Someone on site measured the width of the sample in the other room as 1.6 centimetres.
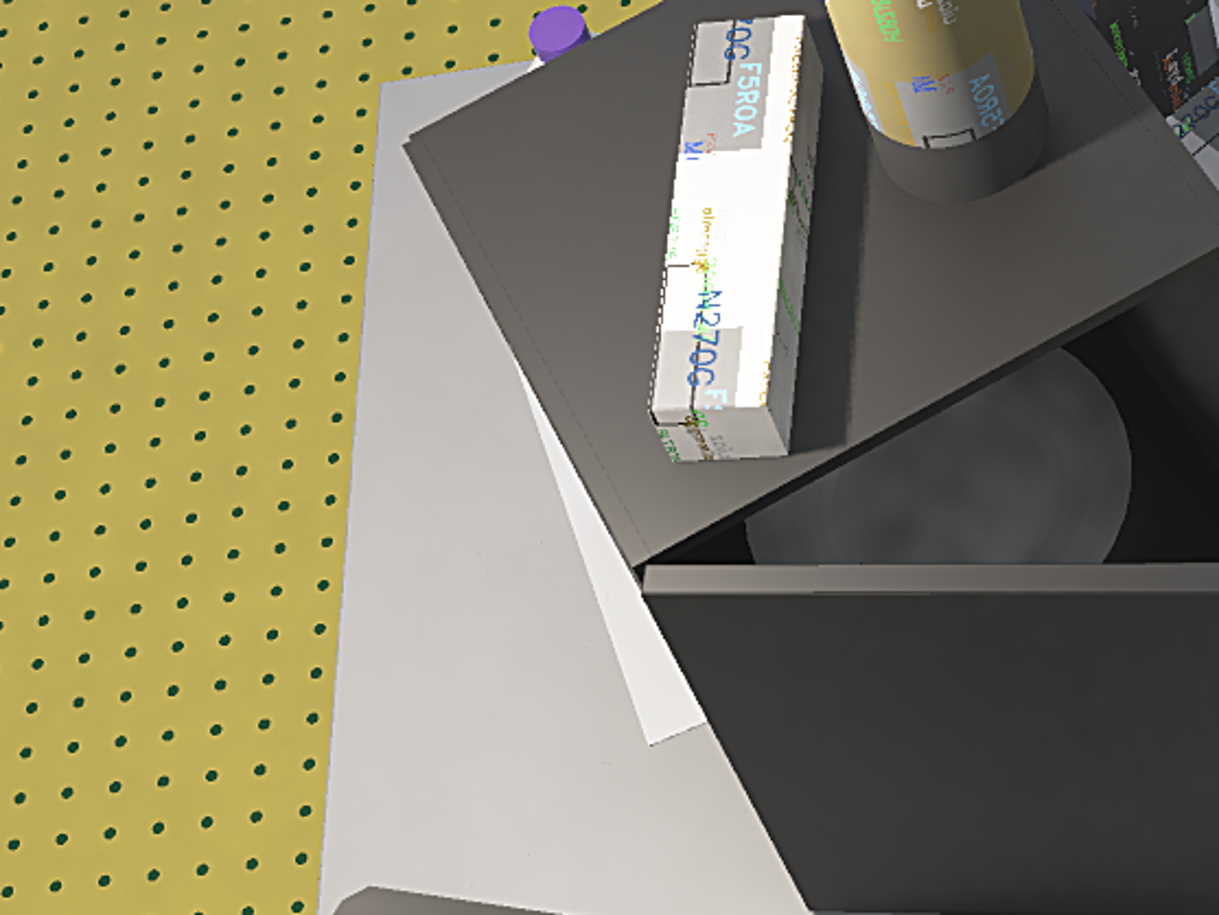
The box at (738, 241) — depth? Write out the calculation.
True size ≈ 5.7 cm
Endpoints: (671, 232), (806, 244)
Size in pixels = √((806 - 671)² + (244 - 232)²) = 136 px
Focal length ≈ 3460 px
Distance = focal length · true size / size in pixels = 3460 · 5.7 / 136 = 145.0 cm
